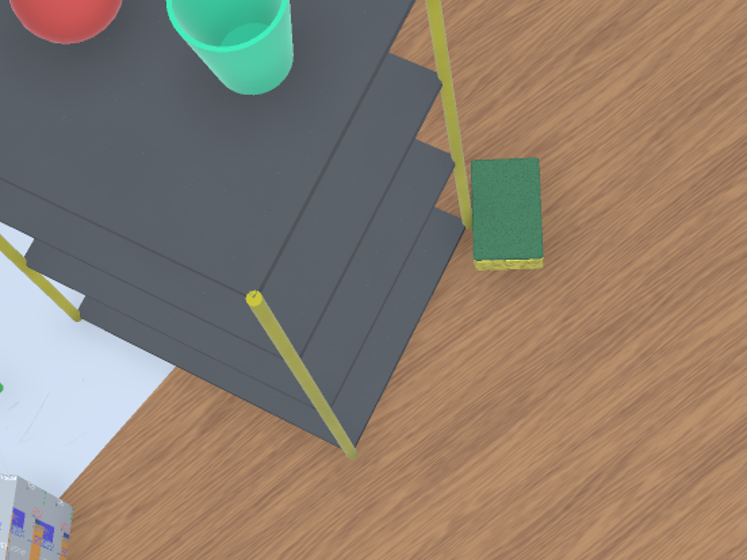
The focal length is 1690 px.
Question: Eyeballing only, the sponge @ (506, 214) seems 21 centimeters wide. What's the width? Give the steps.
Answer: Depth ≈ 140.5 cm
Endpoints: (473, 215), (541, 213)
Size in pixels = √((541 - 473)² + (215 - 213)²) = 68 px
Actual size = depth × size in pixels / focal length = 140.5 × 68 / 1690 = 5.7 cm
